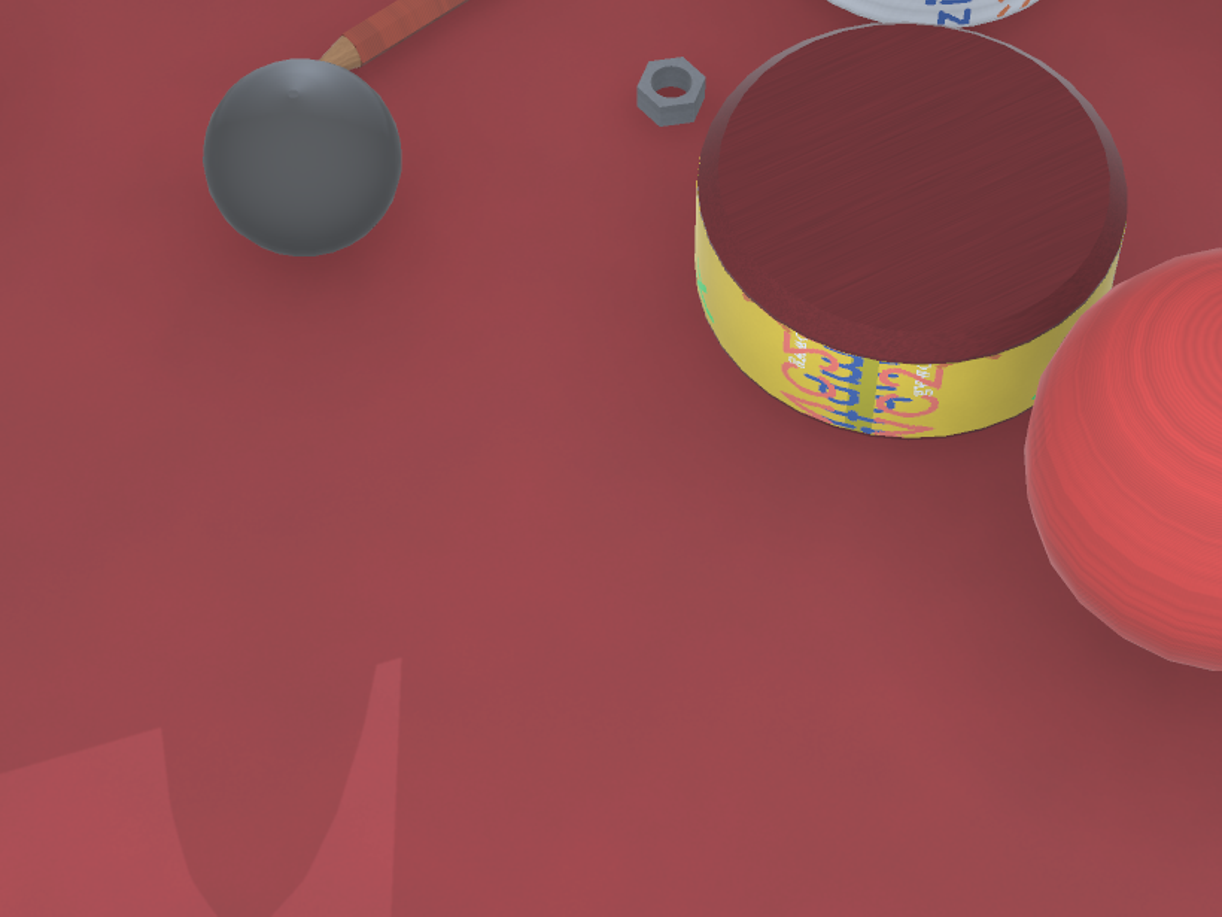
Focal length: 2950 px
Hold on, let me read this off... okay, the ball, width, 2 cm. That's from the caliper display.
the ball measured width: 2 cm
